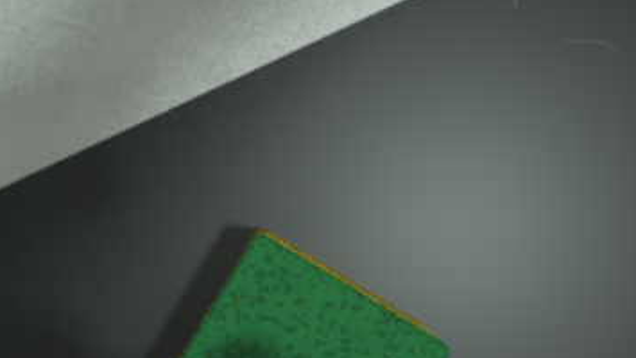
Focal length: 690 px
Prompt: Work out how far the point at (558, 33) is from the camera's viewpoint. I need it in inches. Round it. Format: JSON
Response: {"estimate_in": 10}

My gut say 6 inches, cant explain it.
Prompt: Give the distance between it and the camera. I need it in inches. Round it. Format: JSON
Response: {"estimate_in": 10}

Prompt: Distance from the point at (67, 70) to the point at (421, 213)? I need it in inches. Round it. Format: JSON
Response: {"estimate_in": 5}

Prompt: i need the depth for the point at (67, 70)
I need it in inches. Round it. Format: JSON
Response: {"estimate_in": 9}

